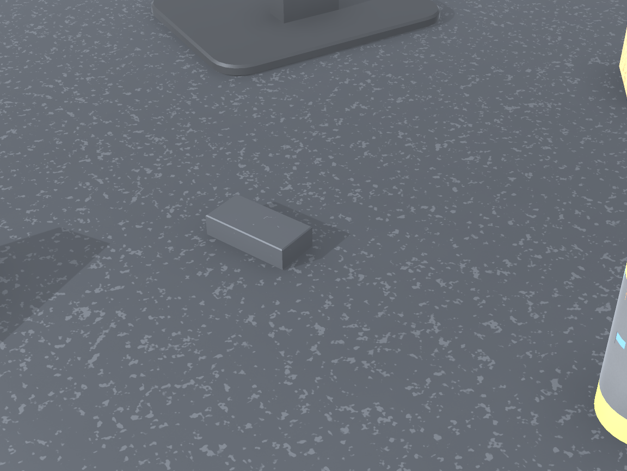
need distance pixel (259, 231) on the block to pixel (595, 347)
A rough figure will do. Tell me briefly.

Roughly 8 inches in a straight line.

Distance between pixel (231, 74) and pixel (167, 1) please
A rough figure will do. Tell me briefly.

Looks like 6 inches.

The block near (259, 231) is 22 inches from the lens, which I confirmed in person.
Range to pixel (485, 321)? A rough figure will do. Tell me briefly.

That's 20 inches.

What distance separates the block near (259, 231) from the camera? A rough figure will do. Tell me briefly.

22 inches.

